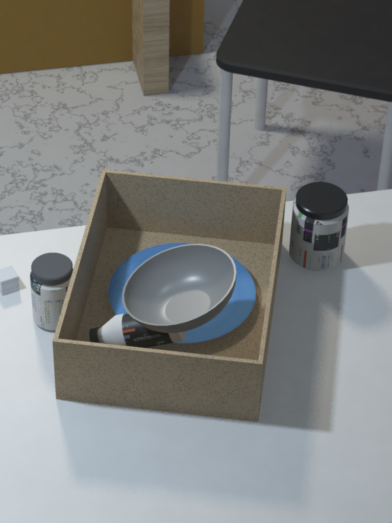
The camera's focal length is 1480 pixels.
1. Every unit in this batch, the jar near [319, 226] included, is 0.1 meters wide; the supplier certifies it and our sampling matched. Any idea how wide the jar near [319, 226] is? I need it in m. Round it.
0.1 meters
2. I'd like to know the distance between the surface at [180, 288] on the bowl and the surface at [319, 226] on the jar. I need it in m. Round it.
0.3 meters
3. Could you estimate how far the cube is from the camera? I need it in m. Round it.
2.7 meters
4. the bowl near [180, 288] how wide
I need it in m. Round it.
0.2 meters
